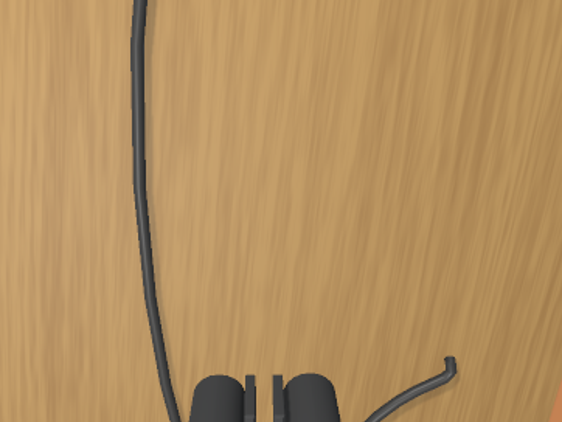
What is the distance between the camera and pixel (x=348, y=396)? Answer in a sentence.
The depth is 259 mm.

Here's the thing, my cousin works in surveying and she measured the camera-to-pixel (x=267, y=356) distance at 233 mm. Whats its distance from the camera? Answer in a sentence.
The depth is 233 mm.

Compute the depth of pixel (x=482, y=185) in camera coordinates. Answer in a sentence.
It's 216 mm away.

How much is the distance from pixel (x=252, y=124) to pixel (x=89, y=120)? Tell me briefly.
Straight line: 54 mm.

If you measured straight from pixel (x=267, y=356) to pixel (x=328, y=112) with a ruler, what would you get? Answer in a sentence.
It comes to 95 mm.

